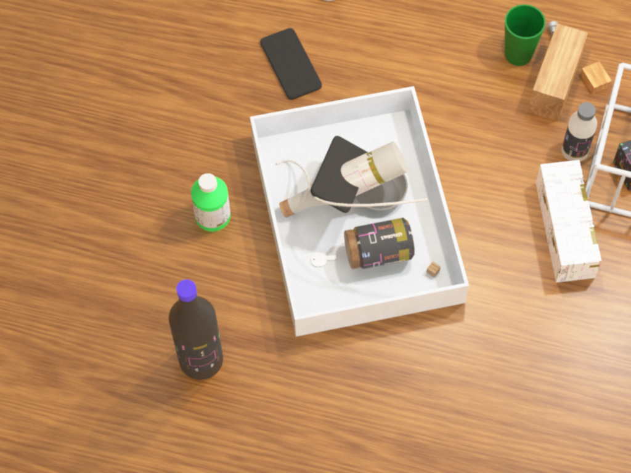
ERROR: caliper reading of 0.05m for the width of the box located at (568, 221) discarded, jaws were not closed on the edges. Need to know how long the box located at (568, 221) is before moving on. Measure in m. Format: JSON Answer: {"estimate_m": 0.21}
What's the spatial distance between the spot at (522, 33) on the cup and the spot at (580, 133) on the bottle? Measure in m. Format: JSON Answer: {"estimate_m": 0.27}
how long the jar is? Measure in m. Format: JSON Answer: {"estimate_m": 0.12}
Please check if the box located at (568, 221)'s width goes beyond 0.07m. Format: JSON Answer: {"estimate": true}
